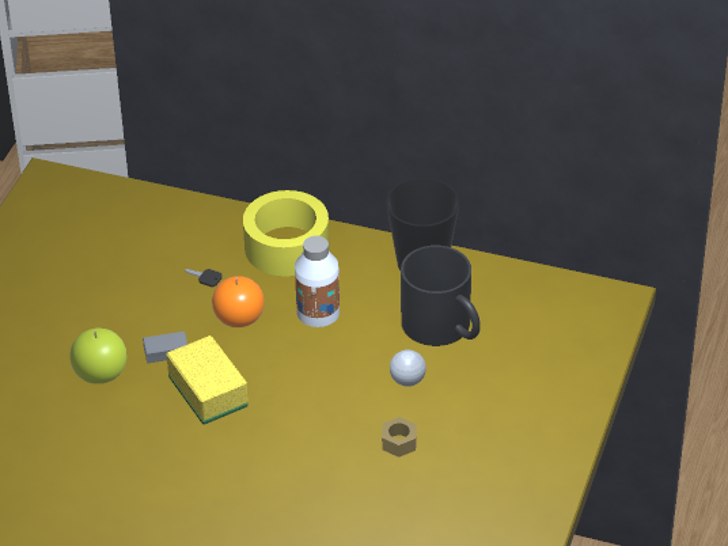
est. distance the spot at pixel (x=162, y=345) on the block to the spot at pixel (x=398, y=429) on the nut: 0.31 m
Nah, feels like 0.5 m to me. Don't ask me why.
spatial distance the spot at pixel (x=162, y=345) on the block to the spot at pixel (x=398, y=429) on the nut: 0.31 m
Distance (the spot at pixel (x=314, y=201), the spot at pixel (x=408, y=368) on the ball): 0.3 m
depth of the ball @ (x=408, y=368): 2.73 m
